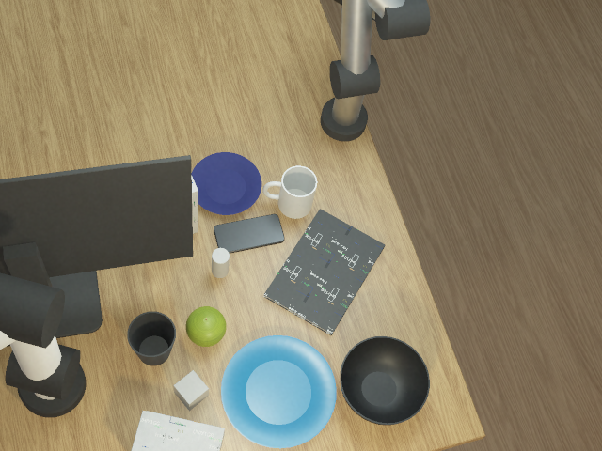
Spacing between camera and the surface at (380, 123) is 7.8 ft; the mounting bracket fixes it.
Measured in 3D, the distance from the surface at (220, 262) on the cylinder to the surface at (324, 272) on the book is 0.6 ft.
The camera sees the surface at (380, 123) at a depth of 7.8 ft.
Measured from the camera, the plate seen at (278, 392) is 4.5 ft away.
